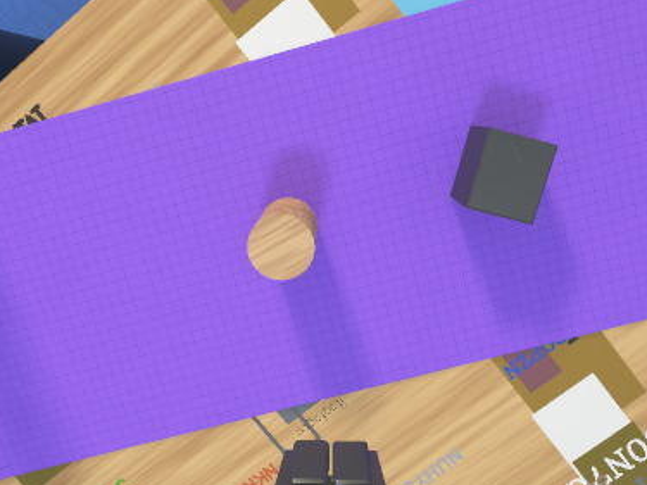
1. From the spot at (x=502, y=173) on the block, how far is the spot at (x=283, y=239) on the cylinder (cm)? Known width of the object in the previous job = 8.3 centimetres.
Going straight from the spot at (x=502, y=173) on the block to the spot at (x=283, y=239) on the cylinder covers 13.9 centimetres.
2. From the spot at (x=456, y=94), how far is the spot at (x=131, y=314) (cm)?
The spot at (x=456, y=94) and the spot at (x=131, y=314) are 27.9 centimetres apart.
